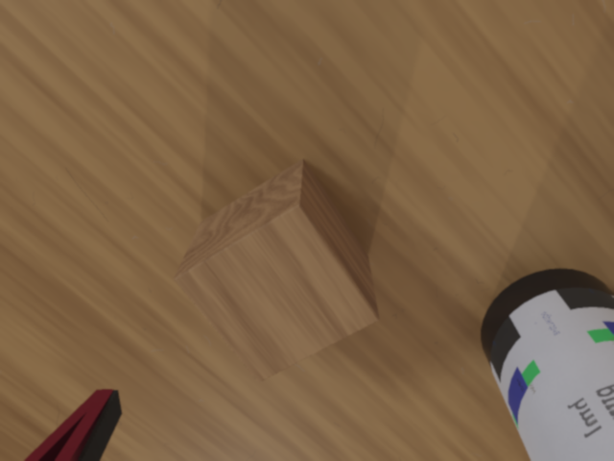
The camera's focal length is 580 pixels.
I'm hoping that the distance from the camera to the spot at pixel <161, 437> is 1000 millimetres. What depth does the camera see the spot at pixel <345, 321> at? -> 179 millimetres
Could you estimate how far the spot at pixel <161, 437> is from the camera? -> 257 millimetres
